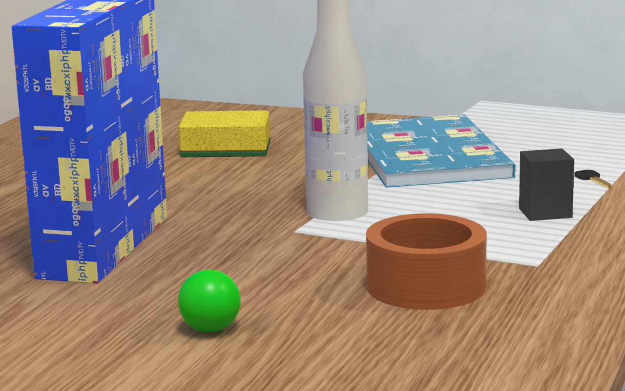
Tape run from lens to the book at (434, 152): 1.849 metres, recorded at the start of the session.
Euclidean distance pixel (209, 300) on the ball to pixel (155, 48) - 0.393 metres.
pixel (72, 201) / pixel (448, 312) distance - 0.396 metres.
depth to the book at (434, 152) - 1.849 metres.
